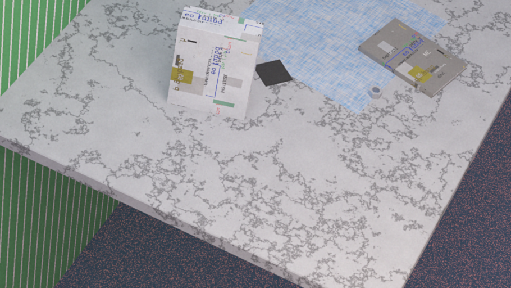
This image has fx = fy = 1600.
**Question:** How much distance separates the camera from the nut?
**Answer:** approximately 3.3 metres

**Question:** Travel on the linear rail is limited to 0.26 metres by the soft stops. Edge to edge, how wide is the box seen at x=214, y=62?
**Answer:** approximately 0.16 metres

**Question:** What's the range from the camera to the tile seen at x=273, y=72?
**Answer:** approximately 3.29 metres

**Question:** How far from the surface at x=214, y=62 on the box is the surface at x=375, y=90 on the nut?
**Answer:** approximately 0.39 metres

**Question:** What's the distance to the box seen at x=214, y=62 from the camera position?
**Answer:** approximately 3.09 metres

